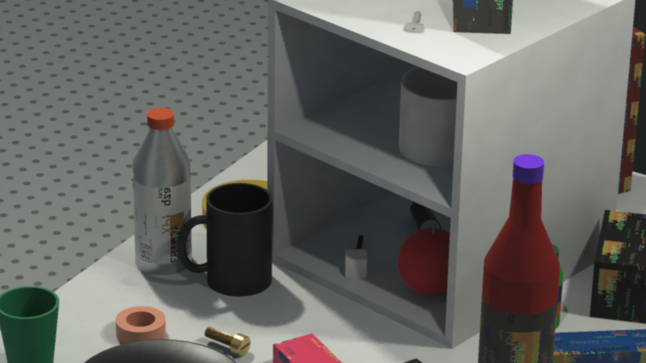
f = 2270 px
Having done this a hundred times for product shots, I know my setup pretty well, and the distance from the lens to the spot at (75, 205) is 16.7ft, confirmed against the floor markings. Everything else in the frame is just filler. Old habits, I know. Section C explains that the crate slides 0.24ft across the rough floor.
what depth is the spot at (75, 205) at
It's 16.7ft.
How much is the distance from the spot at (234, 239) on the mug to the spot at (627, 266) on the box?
1.7ft
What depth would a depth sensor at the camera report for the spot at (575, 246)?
The depth is 9.9ft.
